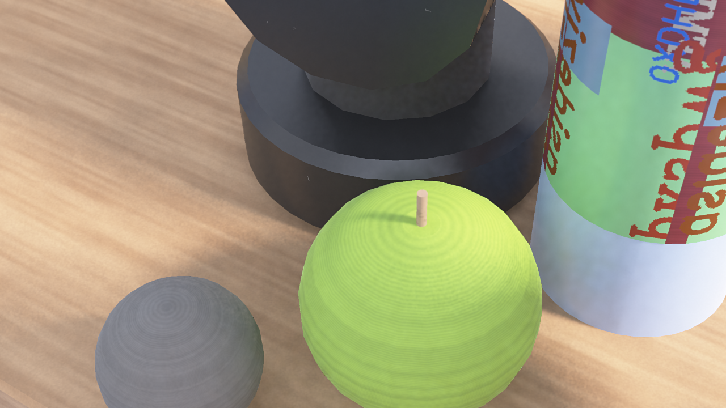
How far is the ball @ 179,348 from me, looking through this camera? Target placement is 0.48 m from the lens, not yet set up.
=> It's 0.233 m away.
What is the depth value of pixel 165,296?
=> I'd estimate 0.241 m.
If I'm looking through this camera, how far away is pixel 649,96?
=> That's 0.221 m.
